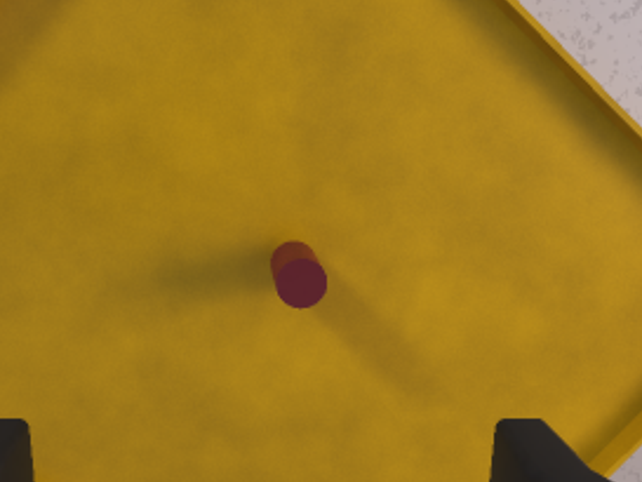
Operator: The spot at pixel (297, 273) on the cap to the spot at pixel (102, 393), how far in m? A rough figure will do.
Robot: 0.1 metres.
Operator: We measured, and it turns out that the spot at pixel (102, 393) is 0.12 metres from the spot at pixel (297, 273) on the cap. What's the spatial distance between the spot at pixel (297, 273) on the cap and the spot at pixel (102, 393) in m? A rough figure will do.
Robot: 0.12 metres.
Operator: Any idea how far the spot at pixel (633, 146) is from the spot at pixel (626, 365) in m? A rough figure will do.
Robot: 0.11 metres.
